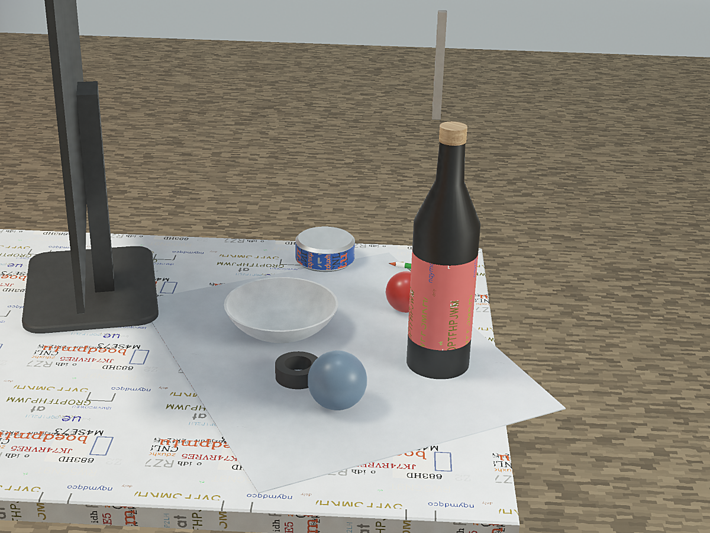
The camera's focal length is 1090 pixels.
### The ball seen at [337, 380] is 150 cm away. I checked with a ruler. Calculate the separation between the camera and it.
150 cm from the camera.

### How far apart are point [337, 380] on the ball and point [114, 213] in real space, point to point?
Straight line: 344.5 cm.

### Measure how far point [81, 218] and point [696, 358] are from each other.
It comes to 273.4 cm.

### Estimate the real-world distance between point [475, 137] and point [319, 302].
It comes to 410.2 cm.

